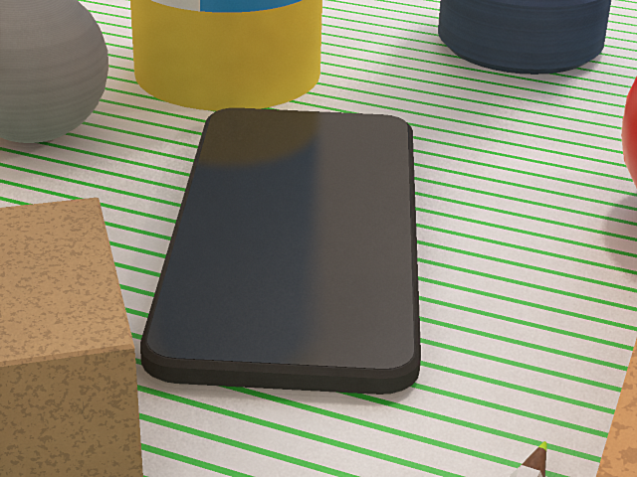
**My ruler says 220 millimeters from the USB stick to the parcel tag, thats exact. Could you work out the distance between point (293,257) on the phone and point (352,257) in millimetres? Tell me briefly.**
Estimated: 18 millimeters.

